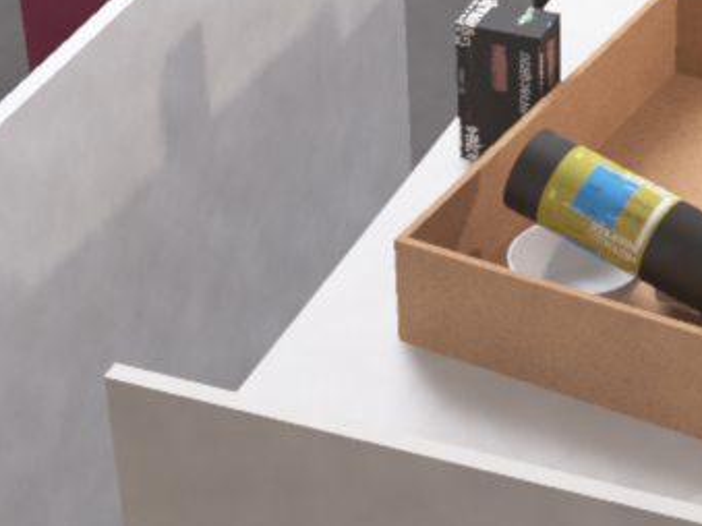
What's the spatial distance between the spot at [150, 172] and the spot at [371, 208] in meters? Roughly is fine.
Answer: ~0.7 meters
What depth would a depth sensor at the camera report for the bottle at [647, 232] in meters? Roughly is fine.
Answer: ~2.5 meters
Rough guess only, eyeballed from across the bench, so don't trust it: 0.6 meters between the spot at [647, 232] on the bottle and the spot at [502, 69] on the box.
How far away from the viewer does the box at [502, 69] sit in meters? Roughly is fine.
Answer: ~2.8 meters
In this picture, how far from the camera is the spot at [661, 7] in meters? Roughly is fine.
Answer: ~2.9 meters
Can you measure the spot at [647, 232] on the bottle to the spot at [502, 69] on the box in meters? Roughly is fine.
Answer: ~0.4 meters
